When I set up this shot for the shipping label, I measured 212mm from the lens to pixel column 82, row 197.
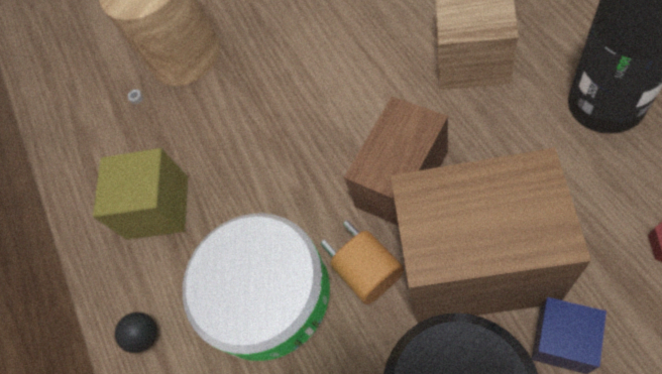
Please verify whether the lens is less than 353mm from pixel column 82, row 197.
yes
